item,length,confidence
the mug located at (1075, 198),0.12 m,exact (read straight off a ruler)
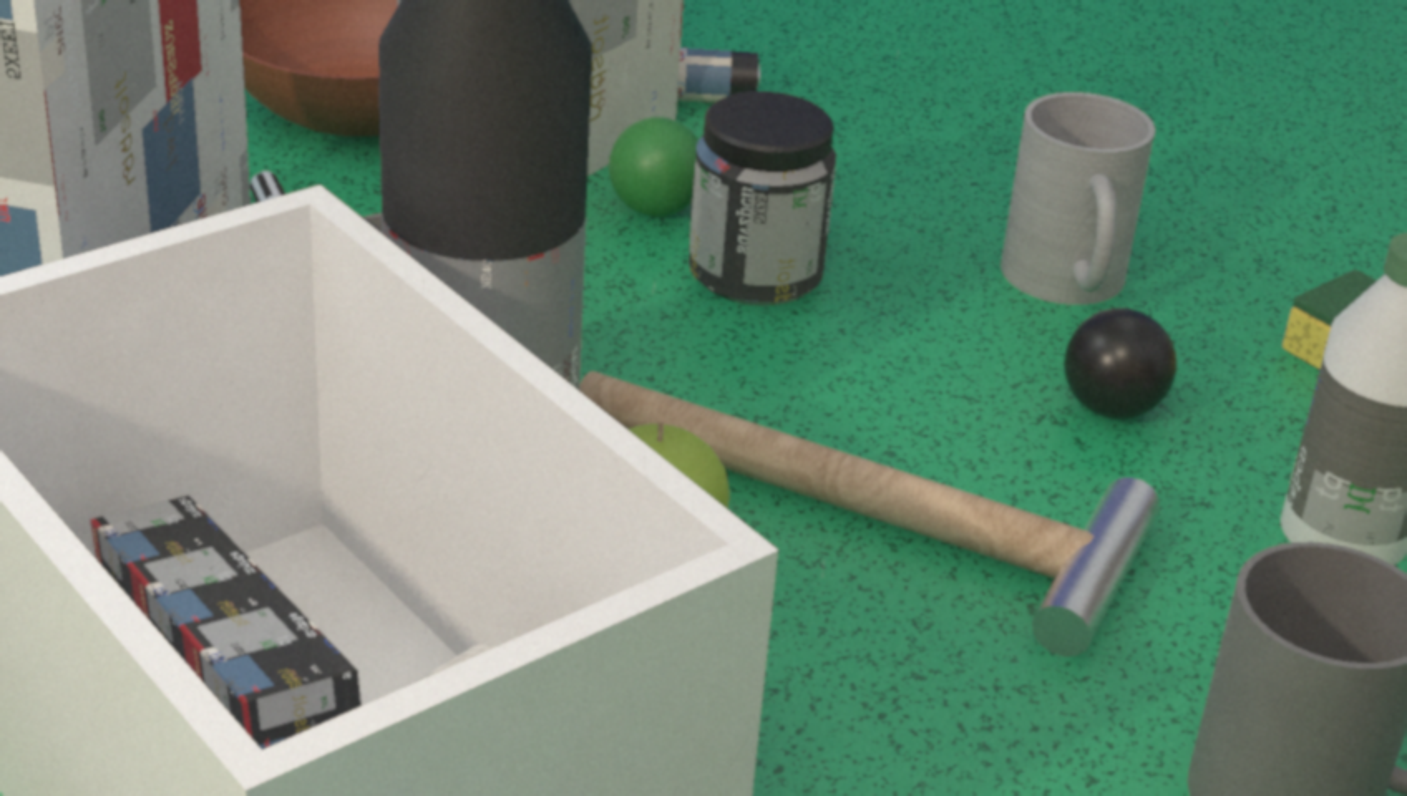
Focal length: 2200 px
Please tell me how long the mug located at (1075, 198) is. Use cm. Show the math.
Real size = 12.0 cm (from the question)
Answer: 12.0 cm
